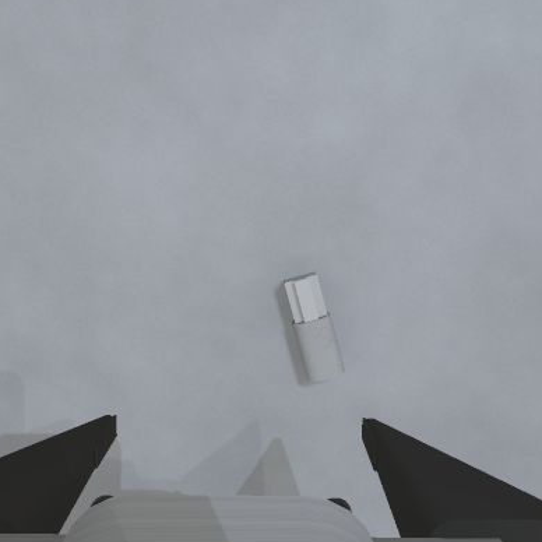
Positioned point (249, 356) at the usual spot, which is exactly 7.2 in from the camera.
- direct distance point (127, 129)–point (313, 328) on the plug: 3.3 in.
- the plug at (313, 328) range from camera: 6.7 in.
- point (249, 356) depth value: 7.2 in.
